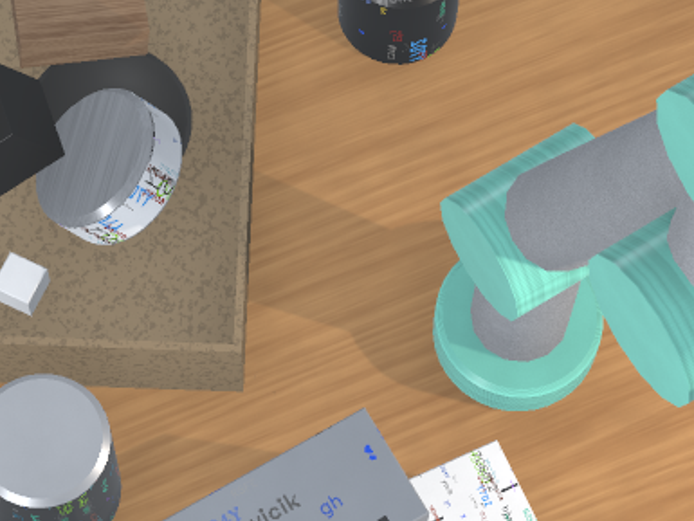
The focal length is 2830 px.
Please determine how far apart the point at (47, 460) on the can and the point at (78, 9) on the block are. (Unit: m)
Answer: About 0.29 meters.
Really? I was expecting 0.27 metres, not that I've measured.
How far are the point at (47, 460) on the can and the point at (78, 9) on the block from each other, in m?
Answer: About 0.29 meters.
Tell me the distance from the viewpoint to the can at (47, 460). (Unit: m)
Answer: About 1.5 meters.
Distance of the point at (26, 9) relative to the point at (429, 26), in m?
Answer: About 0.23 meters.
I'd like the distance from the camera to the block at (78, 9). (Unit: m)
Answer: About 1.64 meters.
